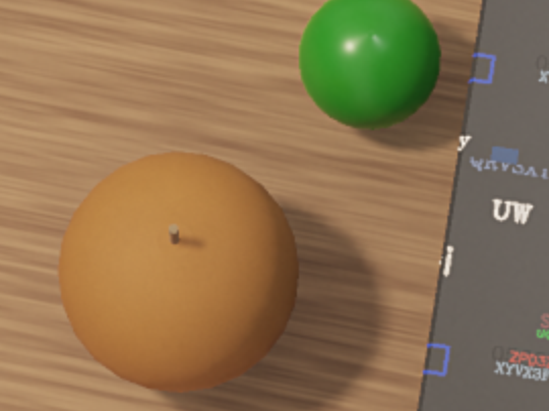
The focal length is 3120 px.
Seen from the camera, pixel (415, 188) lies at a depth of 88 cm.
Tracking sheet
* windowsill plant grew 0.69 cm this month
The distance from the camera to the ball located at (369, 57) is 85 cm.
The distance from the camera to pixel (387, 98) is 85 cm.
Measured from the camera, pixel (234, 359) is 82 cm away.
